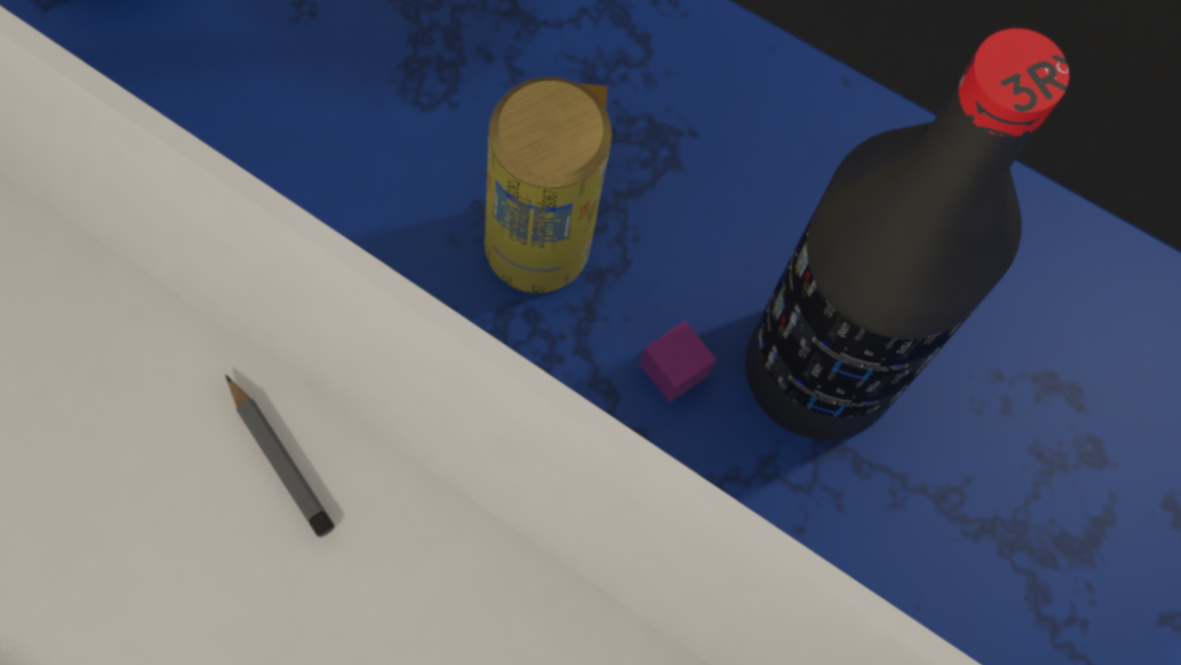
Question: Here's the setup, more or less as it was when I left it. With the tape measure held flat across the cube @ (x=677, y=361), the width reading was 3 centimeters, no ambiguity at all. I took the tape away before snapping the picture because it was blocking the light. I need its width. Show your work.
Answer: Physical span ≈ 3.0 cm, as given
So the width is 3.0 cm.
